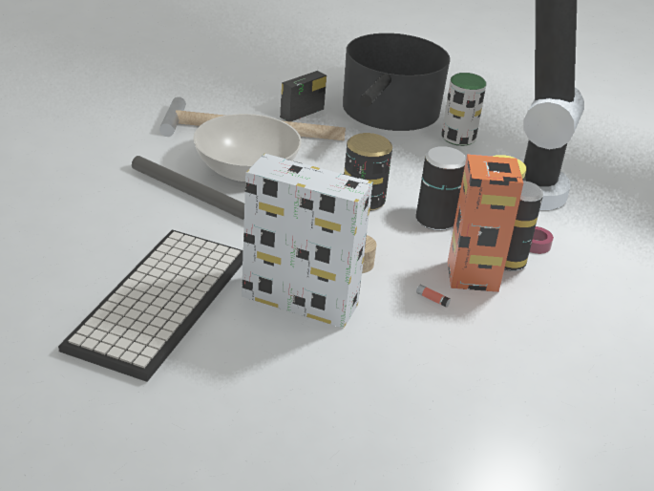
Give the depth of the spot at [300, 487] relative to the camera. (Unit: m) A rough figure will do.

1.08 m

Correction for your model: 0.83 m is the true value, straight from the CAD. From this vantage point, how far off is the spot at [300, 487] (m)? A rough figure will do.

0.83 m

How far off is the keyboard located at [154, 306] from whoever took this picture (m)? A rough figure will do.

1 m

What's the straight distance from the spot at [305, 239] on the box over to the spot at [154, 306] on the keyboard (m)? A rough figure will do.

0.18 m

